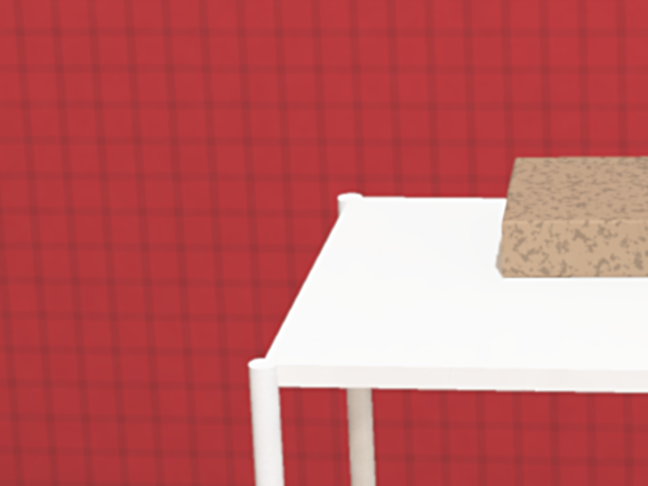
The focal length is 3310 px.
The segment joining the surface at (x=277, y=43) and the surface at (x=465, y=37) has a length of 0.18 m.
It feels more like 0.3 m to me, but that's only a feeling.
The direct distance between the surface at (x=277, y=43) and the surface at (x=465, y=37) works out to 0.18 m.
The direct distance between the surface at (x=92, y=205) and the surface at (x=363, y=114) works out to 0.29 m.
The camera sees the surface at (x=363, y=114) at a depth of 3.13 m.
